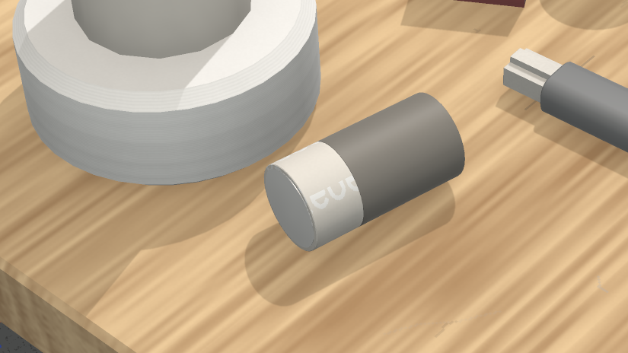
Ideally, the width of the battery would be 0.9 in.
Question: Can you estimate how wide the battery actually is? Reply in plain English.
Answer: It's about 1 in across.

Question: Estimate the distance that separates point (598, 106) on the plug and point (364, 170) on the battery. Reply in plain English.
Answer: Roughly 3 in.

